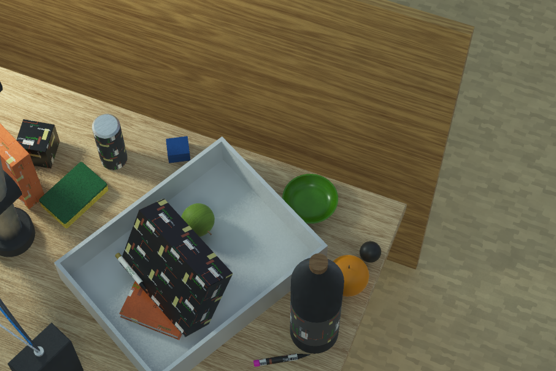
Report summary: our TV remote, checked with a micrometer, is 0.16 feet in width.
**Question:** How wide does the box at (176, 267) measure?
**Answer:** 0.7 feet or so.

